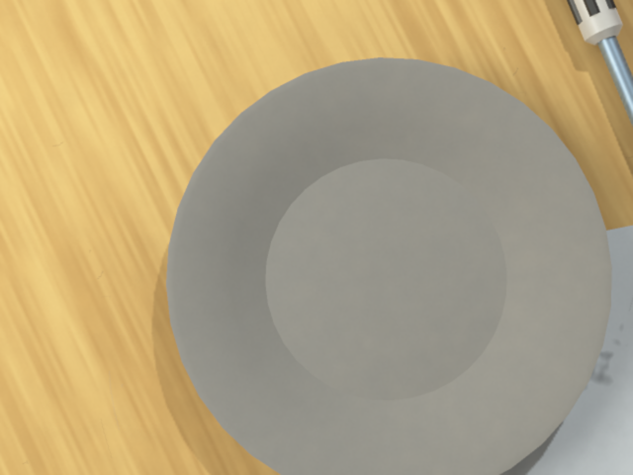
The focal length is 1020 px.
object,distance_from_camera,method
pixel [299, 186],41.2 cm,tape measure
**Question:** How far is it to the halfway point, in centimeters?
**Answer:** 20.6 cm

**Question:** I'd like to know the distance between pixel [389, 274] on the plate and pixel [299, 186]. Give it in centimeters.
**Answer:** approx. 5.1 cm

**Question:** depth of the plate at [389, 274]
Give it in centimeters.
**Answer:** approx. 41 cm

